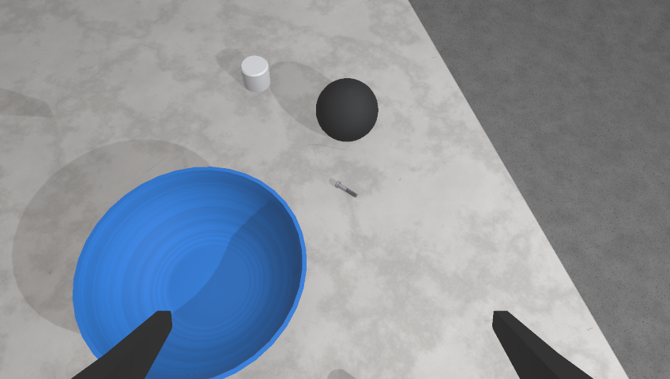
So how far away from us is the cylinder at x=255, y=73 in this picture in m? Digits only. 0.402
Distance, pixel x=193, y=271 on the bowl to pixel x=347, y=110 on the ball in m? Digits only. 0.181
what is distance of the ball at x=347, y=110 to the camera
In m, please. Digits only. 0.354
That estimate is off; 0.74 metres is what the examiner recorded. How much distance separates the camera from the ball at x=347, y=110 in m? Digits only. 0.74
